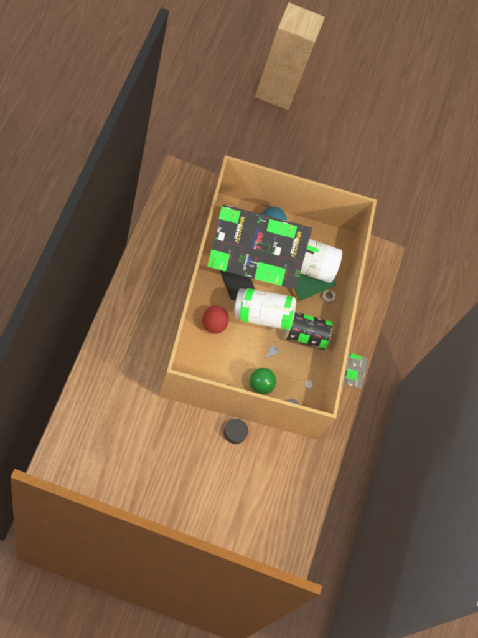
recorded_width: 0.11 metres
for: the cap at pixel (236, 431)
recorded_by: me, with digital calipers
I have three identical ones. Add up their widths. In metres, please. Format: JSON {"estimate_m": 0.33}
